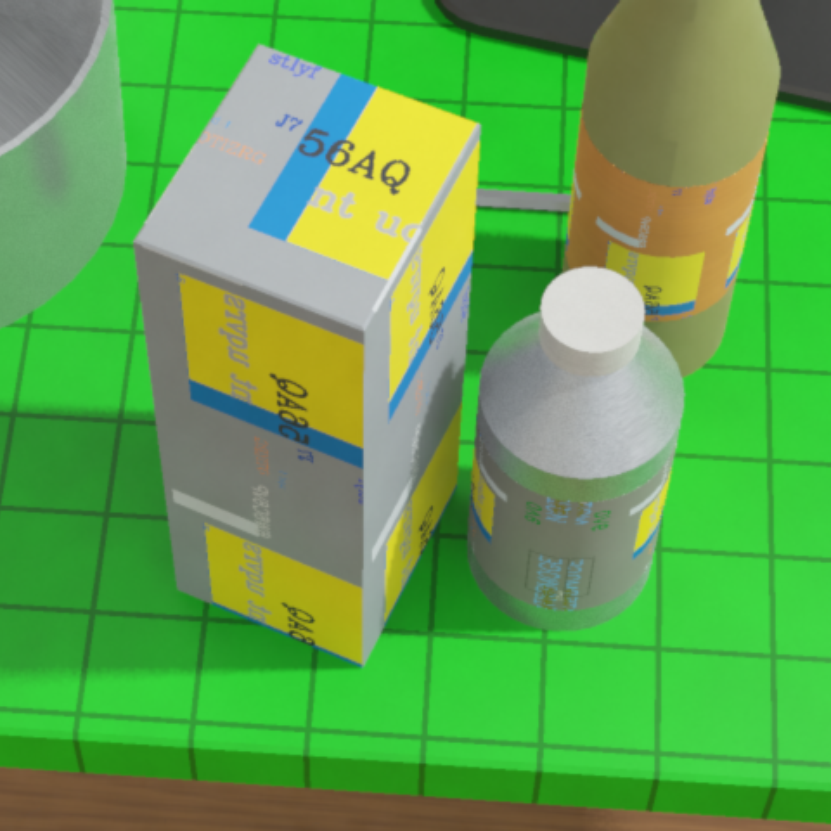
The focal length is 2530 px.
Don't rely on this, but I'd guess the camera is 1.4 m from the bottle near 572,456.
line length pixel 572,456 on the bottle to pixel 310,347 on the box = 0.109 m
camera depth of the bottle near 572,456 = 0.754 m
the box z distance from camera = 0.684 m
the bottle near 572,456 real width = 0.061 m
